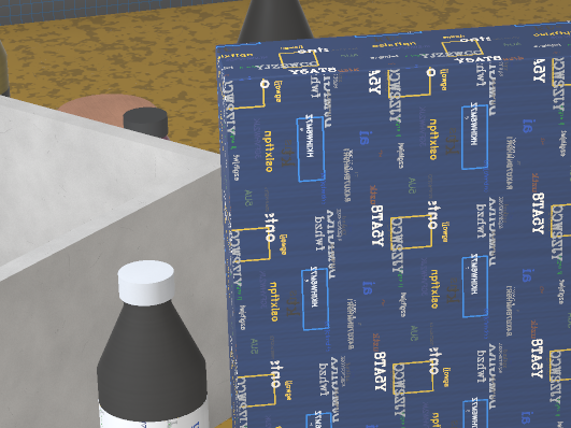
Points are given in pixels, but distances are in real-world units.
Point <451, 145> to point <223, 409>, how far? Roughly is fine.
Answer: ~0.3 meters
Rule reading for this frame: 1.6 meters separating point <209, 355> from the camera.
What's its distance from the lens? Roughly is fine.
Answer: 1.6 meters
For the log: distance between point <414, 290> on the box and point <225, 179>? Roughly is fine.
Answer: ~0.1 meters
